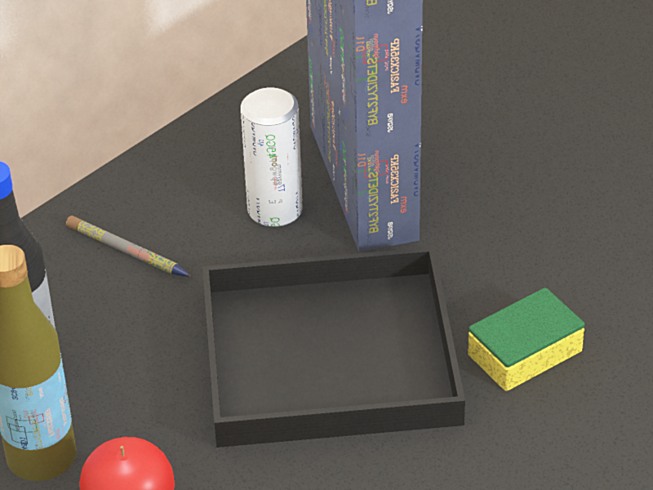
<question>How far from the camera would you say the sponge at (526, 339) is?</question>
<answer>Roughly 173 cm</answer>
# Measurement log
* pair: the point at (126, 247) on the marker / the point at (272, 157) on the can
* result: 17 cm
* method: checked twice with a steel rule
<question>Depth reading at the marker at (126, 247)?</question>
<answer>Roughly 192 cm</answer>
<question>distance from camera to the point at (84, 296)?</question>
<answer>Roughly 188 cm</answer>
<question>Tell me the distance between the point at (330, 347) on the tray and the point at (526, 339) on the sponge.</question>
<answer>Roughly 18 cm</answer>
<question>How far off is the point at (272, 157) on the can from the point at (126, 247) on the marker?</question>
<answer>17 cm</answer>
